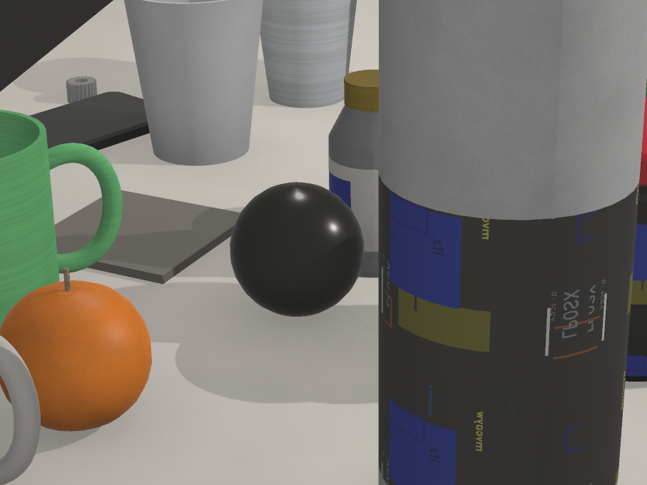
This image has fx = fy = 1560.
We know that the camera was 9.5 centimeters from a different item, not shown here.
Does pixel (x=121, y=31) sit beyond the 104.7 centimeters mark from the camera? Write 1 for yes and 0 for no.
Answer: 1
